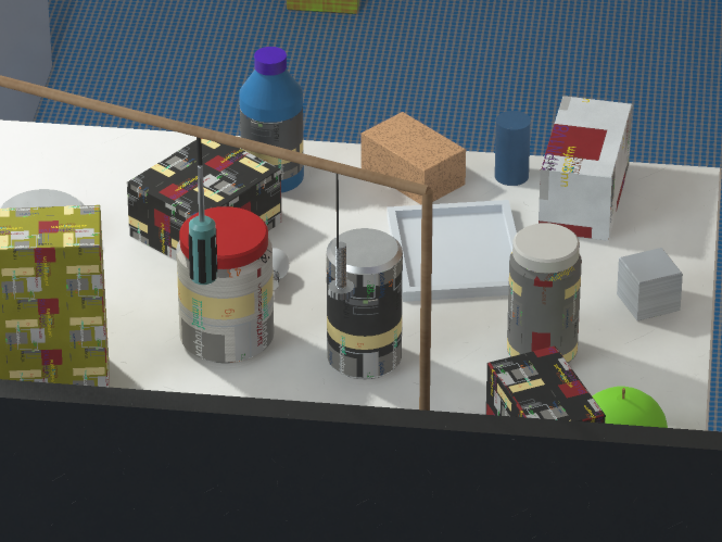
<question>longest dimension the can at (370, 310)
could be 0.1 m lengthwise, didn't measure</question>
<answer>Looks like 0.13 m.</answer>
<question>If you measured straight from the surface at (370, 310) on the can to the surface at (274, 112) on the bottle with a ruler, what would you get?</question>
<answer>Estimated: 0.3 m.</answer>
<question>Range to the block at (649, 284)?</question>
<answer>Roughly 3.01 m.</answer>
